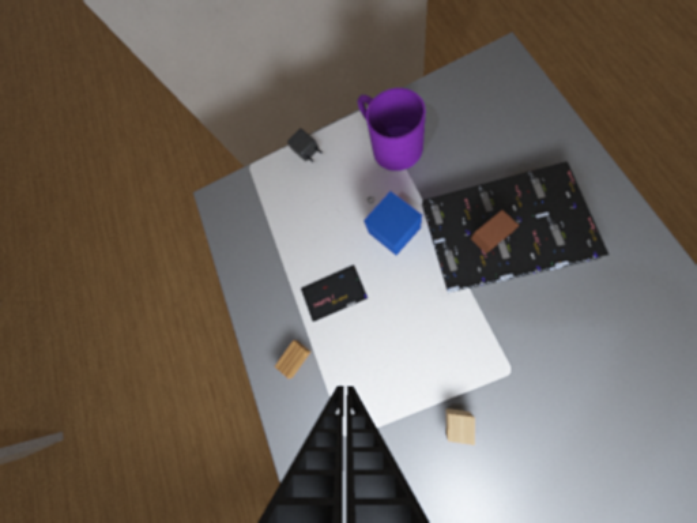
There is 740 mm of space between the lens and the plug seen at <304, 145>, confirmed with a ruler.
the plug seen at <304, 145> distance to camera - 740 mm
